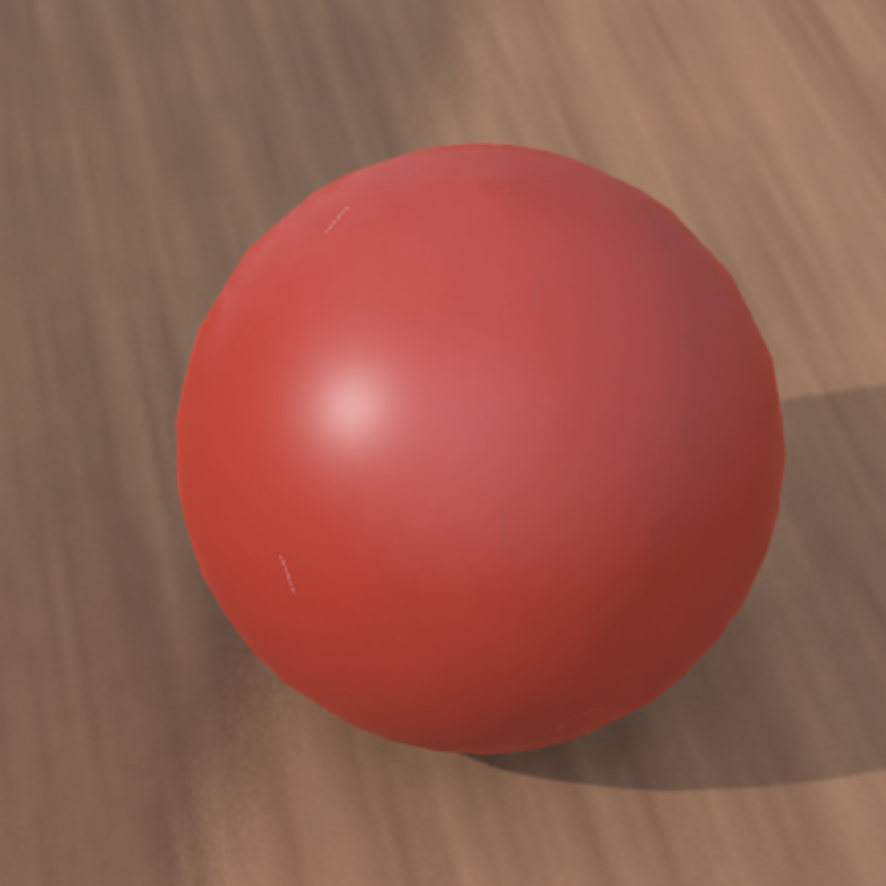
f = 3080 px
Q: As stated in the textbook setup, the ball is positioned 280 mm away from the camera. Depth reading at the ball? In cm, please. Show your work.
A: Depth ~ 28.0 cm (as stated)
So the depth is 28.0 cm.
